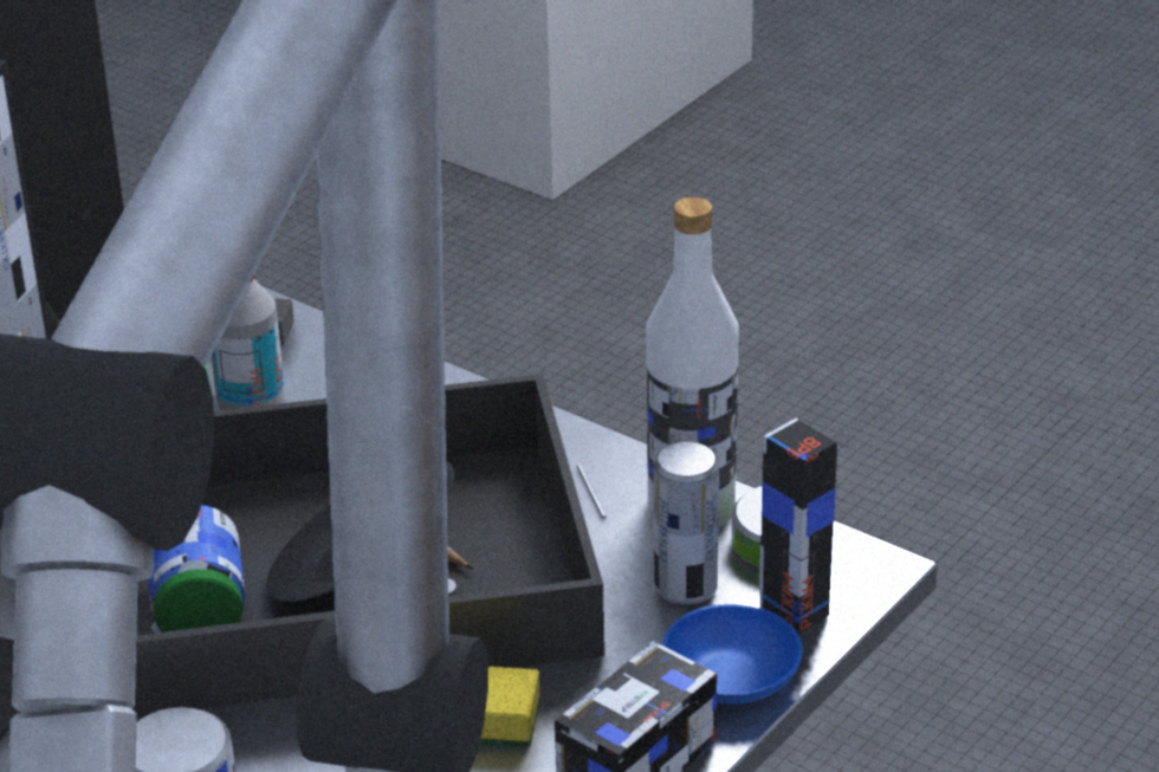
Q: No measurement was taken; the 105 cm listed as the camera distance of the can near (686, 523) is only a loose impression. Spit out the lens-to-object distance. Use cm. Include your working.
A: Actual span ≈ 5.2 cm
Edge pixels: (654, 523), (718, 523)
Span in pixels = 718 - 654 = 64 px
Focal length ≈ 2710 px
Depth = focal length × actual span / span in pixels = 2710 × 5.2 / 64 = 220.2 cm
